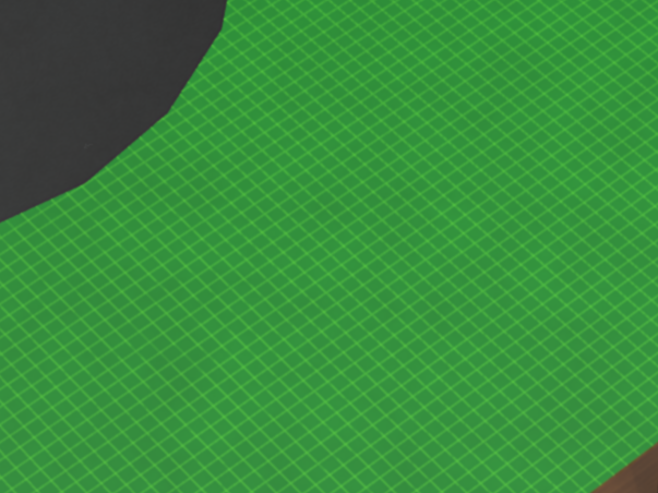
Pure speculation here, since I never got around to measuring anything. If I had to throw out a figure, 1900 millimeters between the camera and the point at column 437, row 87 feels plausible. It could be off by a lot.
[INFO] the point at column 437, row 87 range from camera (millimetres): 2227
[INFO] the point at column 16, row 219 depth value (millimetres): 2164
